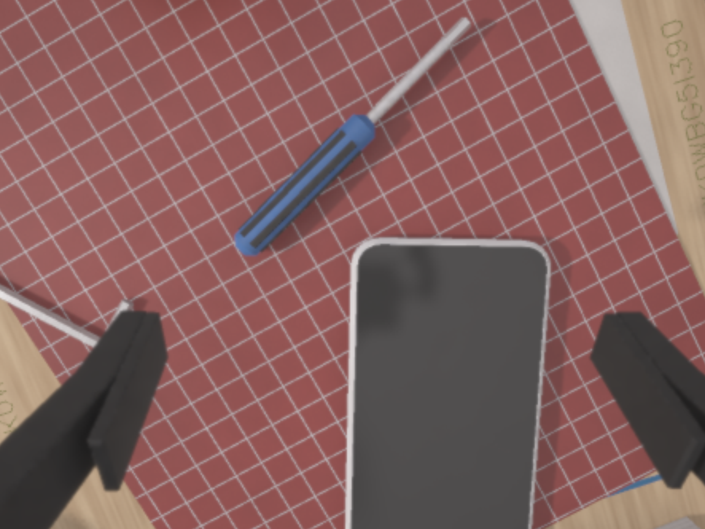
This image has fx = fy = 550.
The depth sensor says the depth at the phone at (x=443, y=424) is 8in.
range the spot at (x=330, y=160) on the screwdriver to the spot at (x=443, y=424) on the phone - 4in
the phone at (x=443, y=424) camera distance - 8in
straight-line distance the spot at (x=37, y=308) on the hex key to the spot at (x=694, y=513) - 10in
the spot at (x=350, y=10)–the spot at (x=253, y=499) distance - 7in
